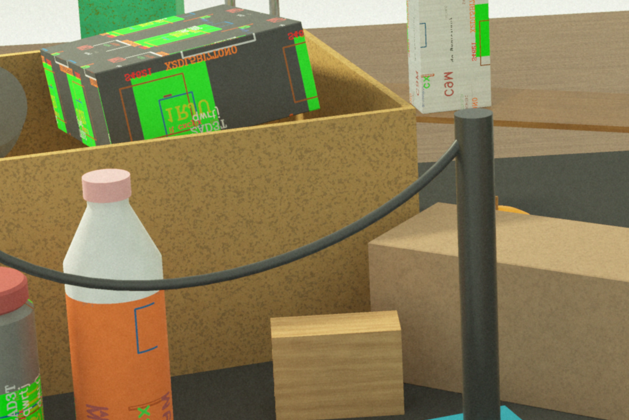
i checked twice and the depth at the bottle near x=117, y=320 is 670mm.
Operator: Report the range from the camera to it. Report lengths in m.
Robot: 0.67 meters from the camera.
